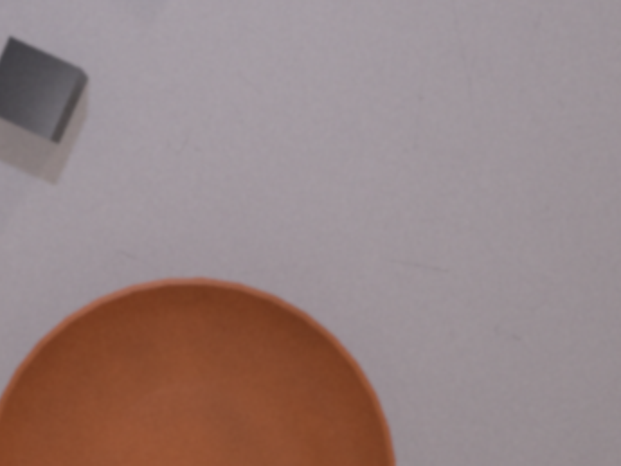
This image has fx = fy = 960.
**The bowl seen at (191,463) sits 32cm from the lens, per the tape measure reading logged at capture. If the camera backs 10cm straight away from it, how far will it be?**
42cm

